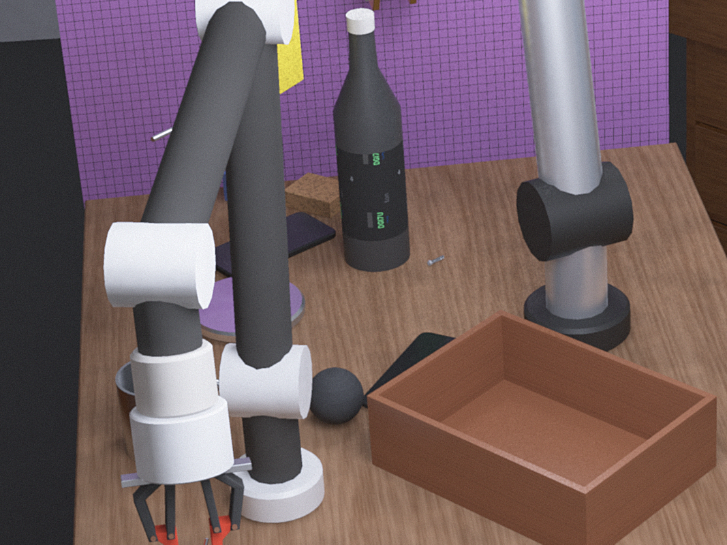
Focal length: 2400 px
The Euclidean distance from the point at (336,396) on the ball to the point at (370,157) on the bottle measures 0.34 m.
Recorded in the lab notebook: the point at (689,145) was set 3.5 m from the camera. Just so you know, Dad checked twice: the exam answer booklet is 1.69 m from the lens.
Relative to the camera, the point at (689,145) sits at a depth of 3.5 m.
